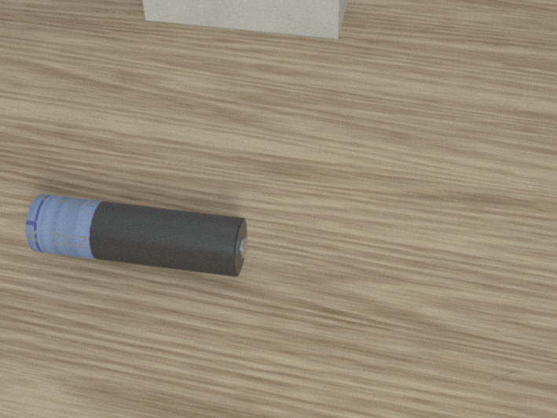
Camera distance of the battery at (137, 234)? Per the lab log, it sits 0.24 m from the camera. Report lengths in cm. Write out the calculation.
Distance ≈ 24.0 cm (given)
No estimate is needed, so the answer is 24.0 cm.
